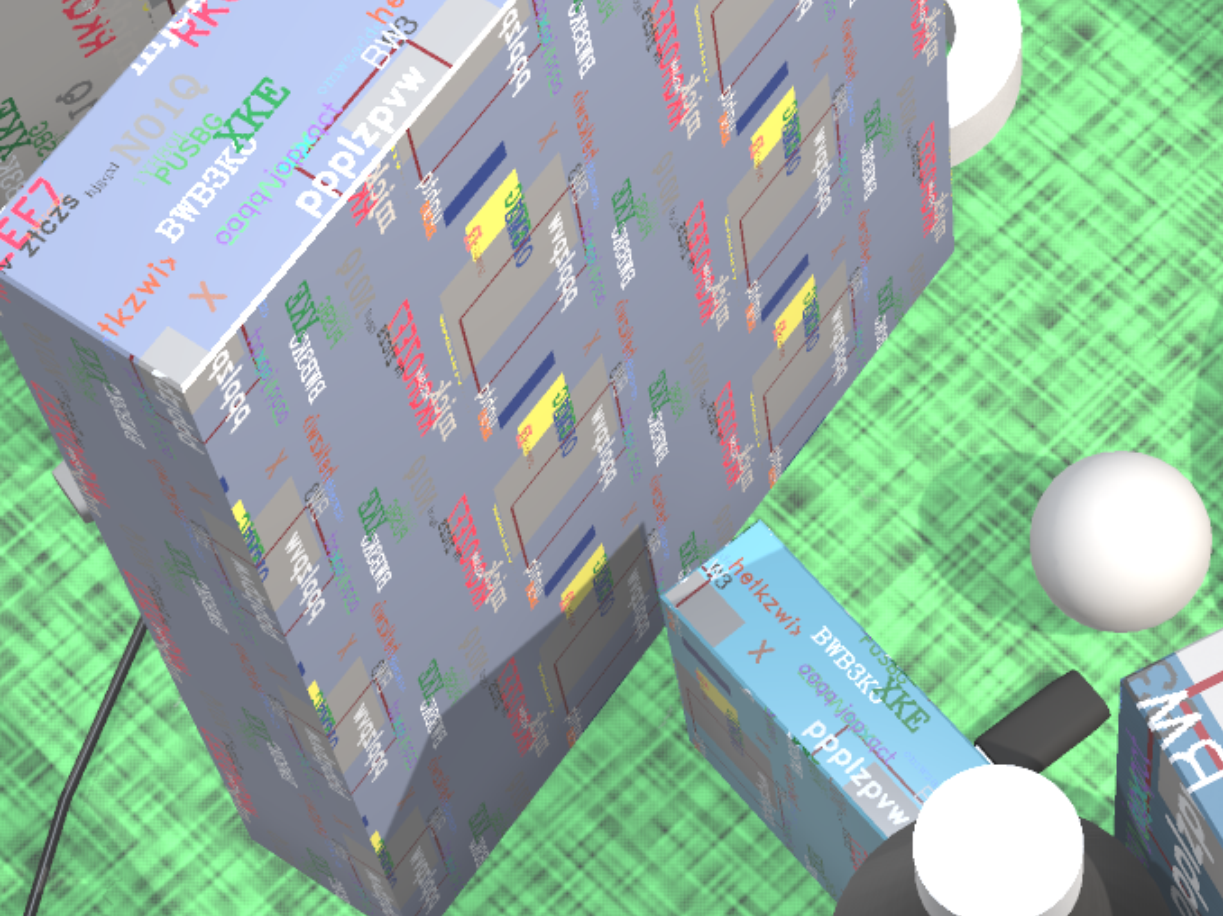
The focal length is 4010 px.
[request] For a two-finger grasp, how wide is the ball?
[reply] 4.2 centimetres
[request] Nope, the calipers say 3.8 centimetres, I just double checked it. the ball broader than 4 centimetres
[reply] No
